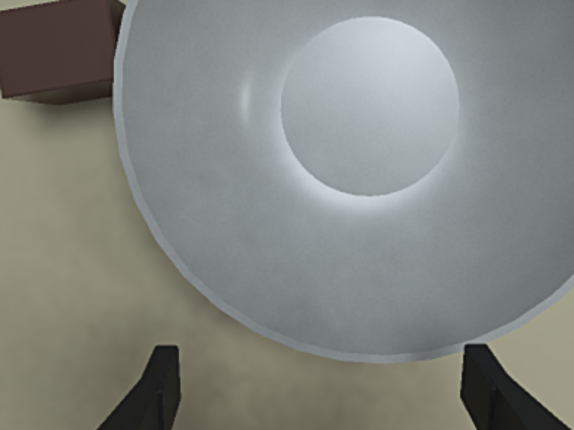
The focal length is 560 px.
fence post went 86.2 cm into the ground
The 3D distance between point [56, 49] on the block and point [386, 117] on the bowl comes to 12.6 cm.
